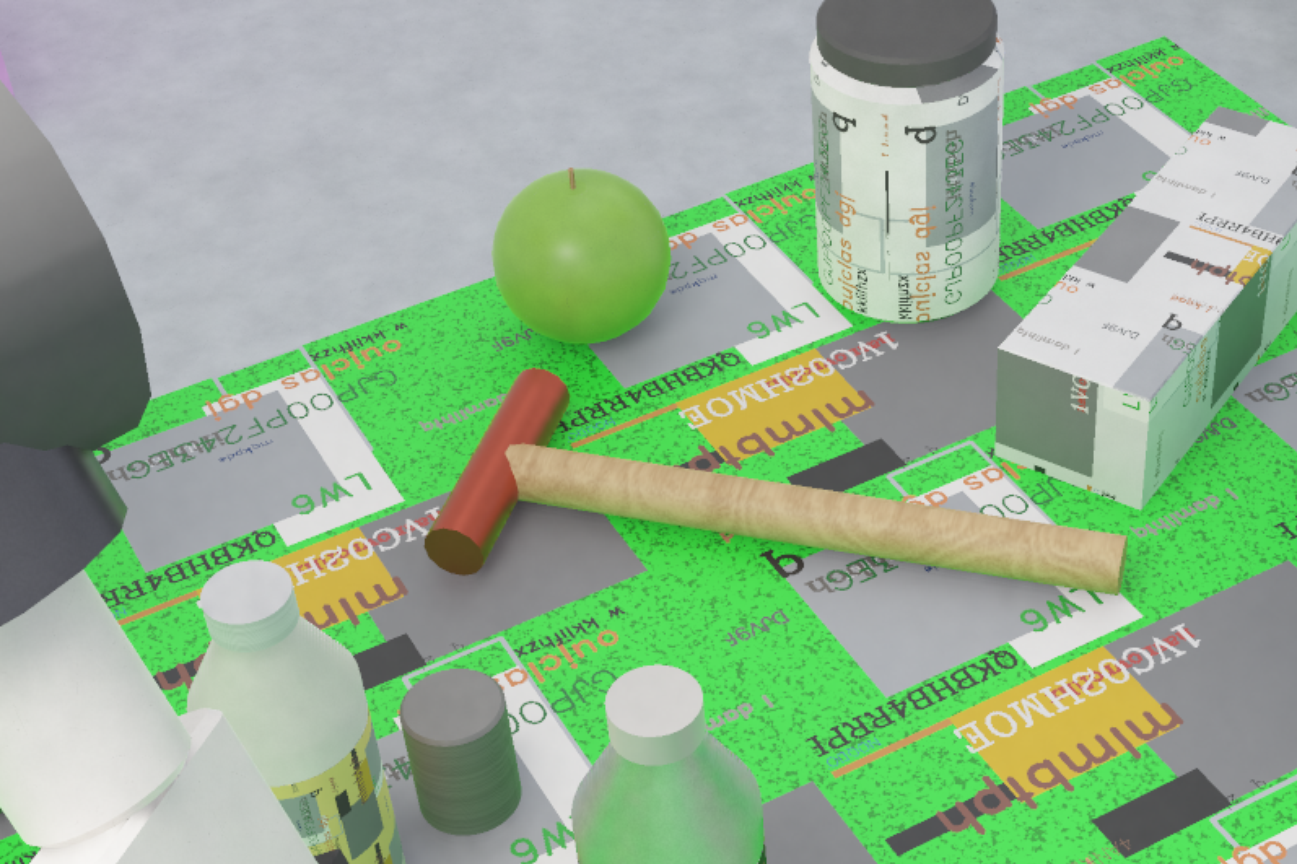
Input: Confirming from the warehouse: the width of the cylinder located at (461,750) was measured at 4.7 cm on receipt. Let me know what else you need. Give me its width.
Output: 4.7 cm
